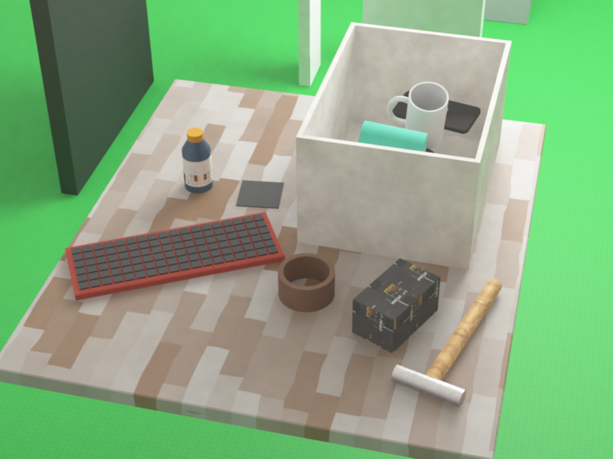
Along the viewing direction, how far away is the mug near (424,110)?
I'd say 6.8 feet.
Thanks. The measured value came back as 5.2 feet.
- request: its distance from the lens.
The stated value is 5.2 feet.
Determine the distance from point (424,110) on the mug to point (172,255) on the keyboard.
It comes to 1.3 feet.
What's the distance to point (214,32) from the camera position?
It's 10 feet away.
